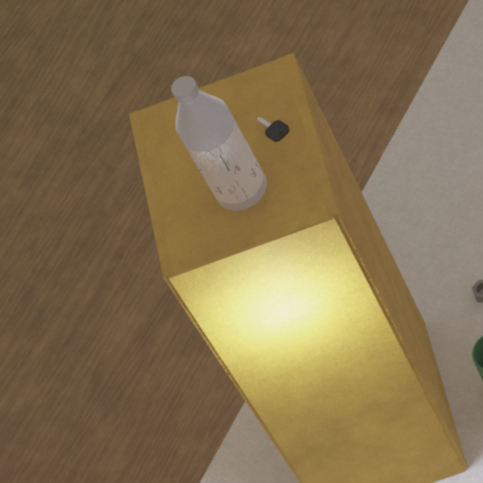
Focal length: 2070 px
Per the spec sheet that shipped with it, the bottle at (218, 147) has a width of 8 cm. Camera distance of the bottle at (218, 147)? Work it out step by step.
Physical span ≈ 8.0 cm (from the question)
Opposite edges: (191, 156), (238, 128)
Span in pixels = √((238 - 191)² + (156 - 128)²) = 55 px
Depth = focal length × physical span / span in pixels = 2070 × 8.0 / 55 = 301.1 cm
